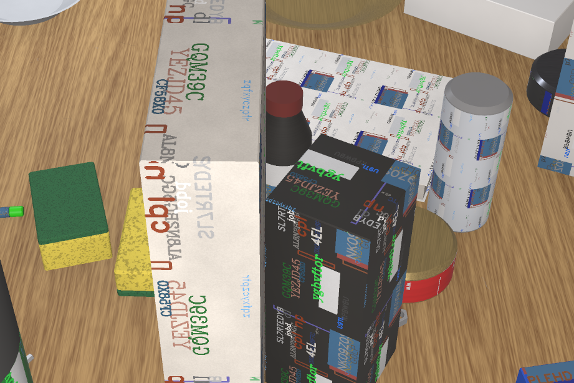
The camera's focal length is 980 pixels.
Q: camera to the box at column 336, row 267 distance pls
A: It's about 595 mm away.
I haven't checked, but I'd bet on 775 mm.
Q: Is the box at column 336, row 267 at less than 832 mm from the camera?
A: yes
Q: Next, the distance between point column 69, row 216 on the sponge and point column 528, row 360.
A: approx 375 mm
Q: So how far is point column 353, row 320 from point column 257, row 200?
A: About 194 mm apart.
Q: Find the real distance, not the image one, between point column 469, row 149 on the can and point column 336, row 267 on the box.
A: Straight line: 218 mm.
